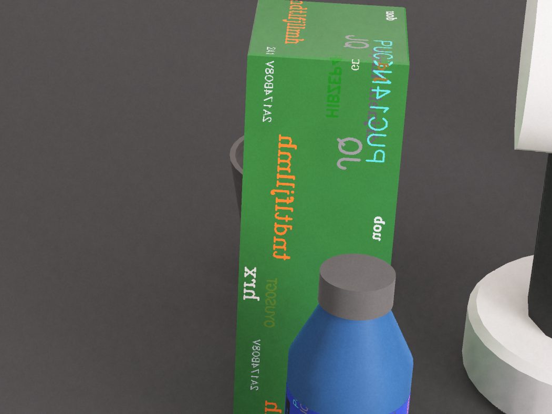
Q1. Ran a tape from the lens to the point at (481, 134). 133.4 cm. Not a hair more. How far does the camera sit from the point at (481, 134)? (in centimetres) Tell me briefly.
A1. It's 133.4 cm away.

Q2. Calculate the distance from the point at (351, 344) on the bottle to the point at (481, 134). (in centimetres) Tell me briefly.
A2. I get 60.9 cm.

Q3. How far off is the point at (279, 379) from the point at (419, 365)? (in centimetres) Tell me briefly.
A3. Straight line: 13.6 cm.

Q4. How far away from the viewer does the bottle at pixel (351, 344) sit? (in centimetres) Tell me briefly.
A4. That's 75.8 cm.

